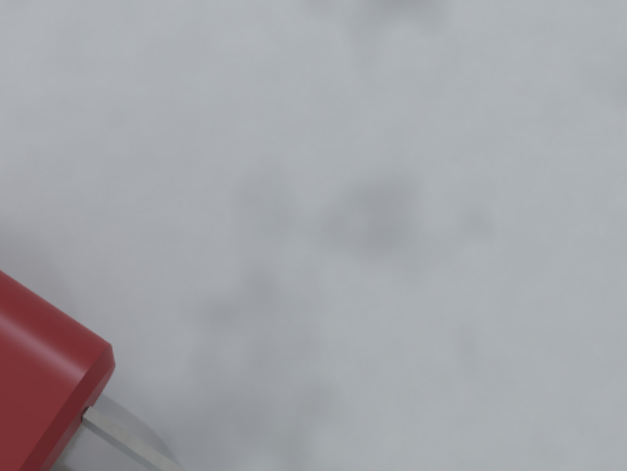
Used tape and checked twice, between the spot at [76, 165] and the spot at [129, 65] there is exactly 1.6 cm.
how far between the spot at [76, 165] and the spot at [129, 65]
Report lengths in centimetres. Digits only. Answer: 1.6
